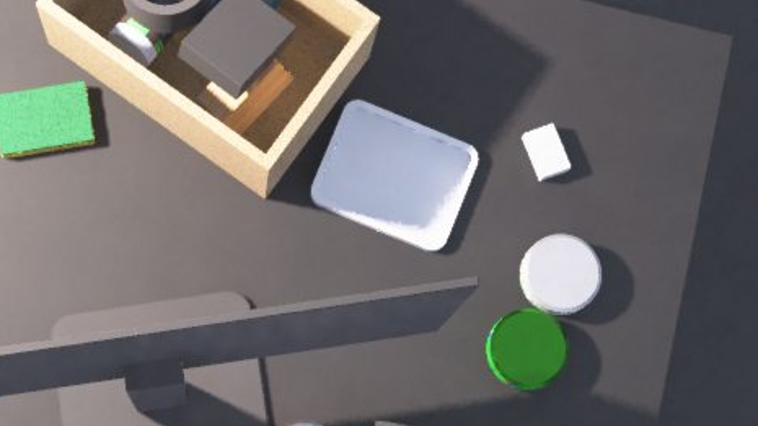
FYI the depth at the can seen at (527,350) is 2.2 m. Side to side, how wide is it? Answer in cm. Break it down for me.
Depth = 220.0 cm (from the question)
Edges: (488, 349), (568, 349)
Size in the image = 568 − 488 = 80 px
Focal length ≈ 2030 px
Real size = depth × size in the image / focal length = 220.0 × 80 / 2030 = 8.7 cm
